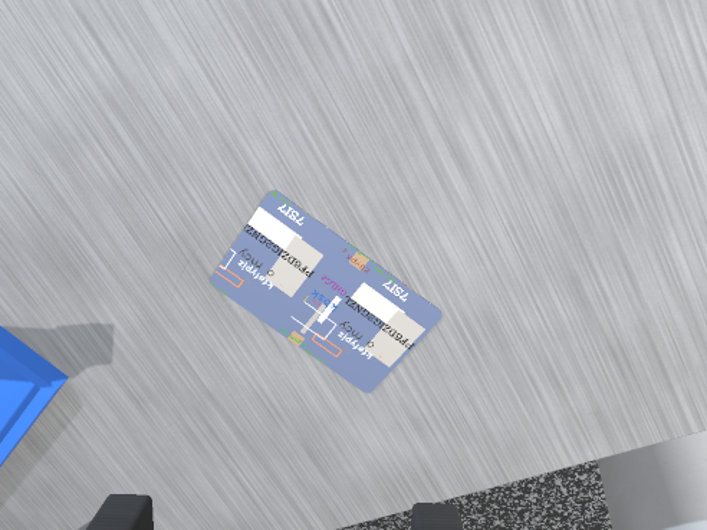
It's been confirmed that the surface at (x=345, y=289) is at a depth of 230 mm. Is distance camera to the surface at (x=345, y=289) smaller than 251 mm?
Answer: Yes
